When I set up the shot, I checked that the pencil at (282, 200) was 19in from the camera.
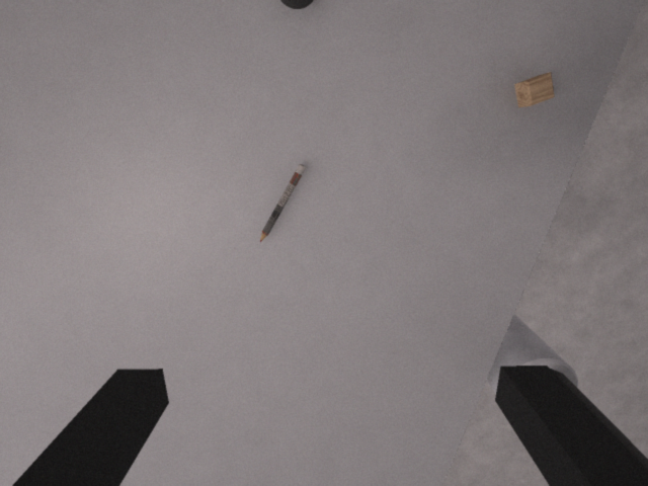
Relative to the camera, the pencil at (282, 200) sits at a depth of 19in.
